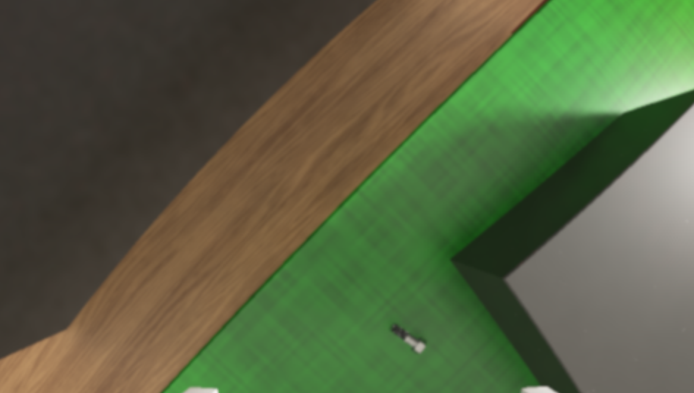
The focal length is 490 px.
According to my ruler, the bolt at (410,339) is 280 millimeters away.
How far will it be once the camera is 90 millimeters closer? It works out to 190 millimeters.
